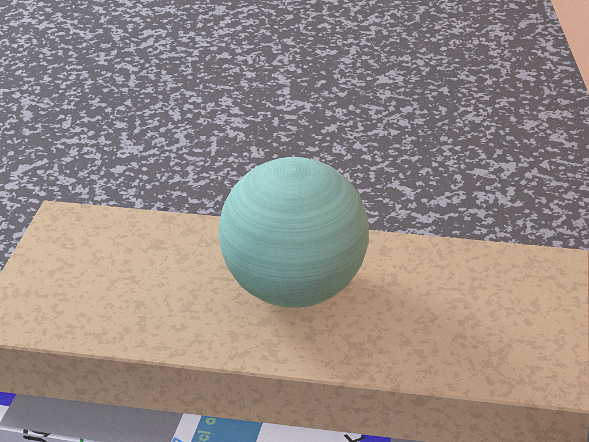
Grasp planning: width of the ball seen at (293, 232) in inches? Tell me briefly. 2.1 in wide.
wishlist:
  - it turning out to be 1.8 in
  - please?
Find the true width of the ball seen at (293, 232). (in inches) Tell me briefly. I'd put it at 2.1 in.
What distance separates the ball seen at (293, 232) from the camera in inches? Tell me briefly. It's roughly 17 in from the lens.
